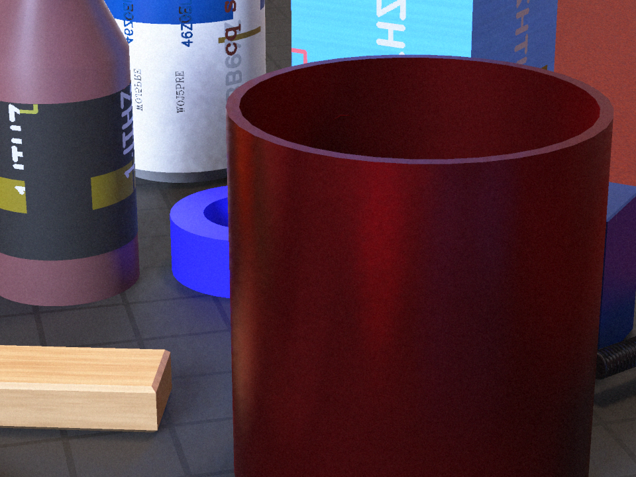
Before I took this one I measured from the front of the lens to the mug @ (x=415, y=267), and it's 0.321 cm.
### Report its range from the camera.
It looks closer to 0.321 m, so I'd double-check that 0.321 cm.

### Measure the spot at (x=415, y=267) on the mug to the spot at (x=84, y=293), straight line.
around 0.182 m

